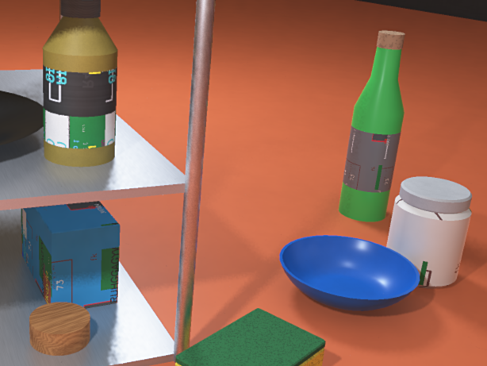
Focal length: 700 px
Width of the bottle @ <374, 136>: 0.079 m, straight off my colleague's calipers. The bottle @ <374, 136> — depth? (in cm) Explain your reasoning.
Real size = 7.9 cm, as given
Endpoints: (352, 122), (401, 129)
Size in the image = √((401 − 352)² + (129 − 122)²) = 49 px
Distance from the camera = focal length × real size ÷ size in the image = 700 × 7.9 ÷ 49 = 112.9 cm
